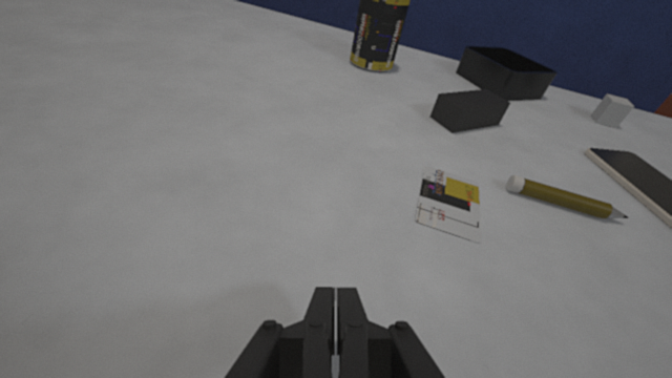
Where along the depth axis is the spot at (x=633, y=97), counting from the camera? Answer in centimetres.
approx. 73.4cm

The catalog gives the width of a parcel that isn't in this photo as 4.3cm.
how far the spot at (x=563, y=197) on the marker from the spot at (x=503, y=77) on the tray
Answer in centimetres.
approx. 26.5cm

